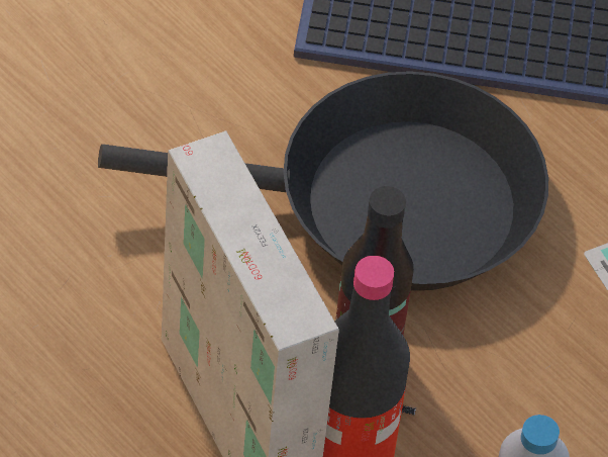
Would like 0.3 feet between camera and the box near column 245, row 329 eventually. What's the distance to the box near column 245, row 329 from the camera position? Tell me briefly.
That's 7.3 feet.

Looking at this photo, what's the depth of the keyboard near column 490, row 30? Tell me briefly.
About 8.9 feet from the camera.

